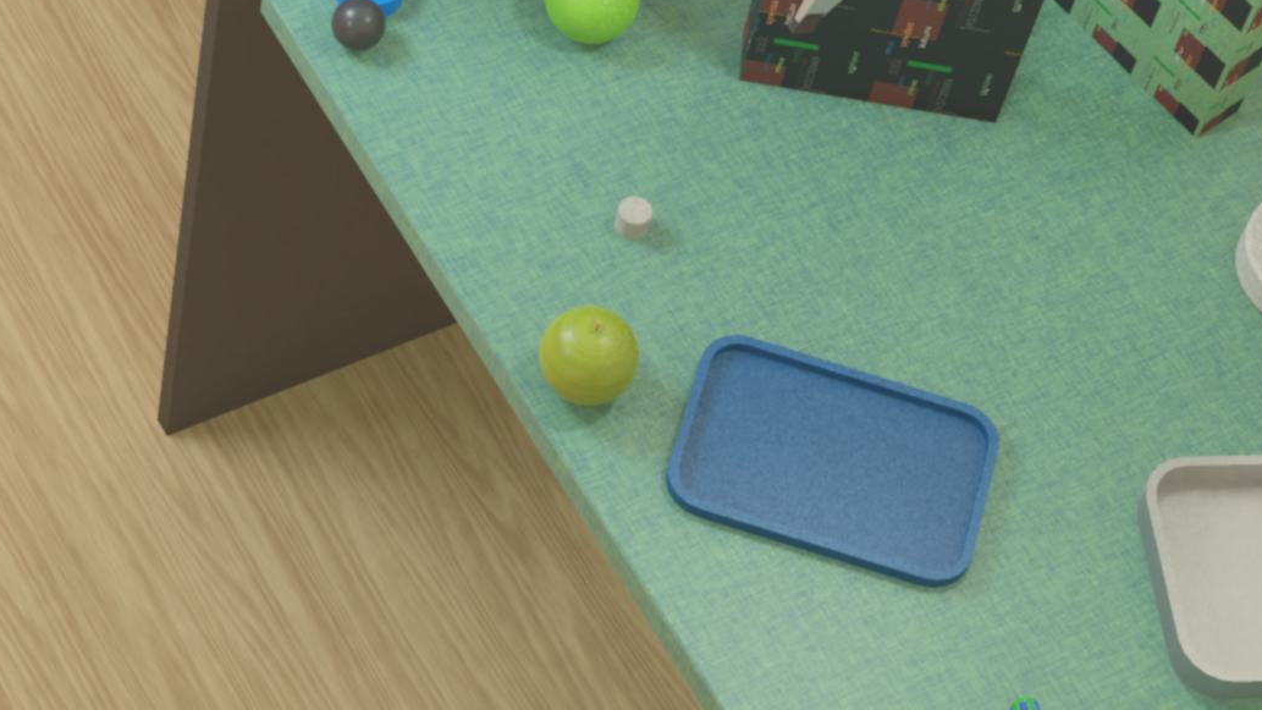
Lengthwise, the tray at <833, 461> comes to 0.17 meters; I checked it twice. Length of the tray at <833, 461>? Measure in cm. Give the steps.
Physical size ~ 17.0 cm, as given
Answer: 17.0 cm
